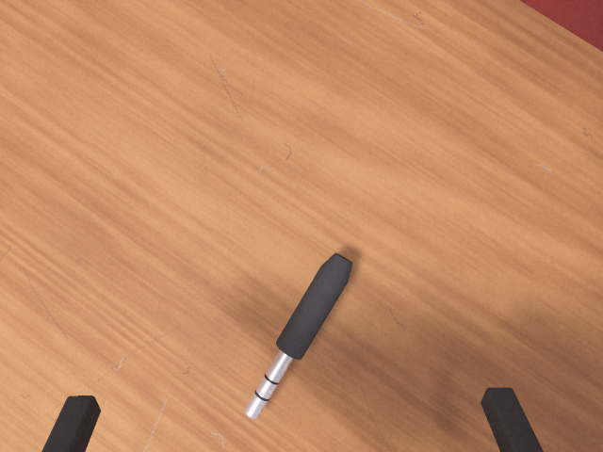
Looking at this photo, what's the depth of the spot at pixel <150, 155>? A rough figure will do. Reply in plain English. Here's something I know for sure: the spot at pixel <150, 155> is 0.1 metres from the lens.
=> Relative to the camera, the spot at pixel <150, 155> sits at a depth of 0.1 metres.
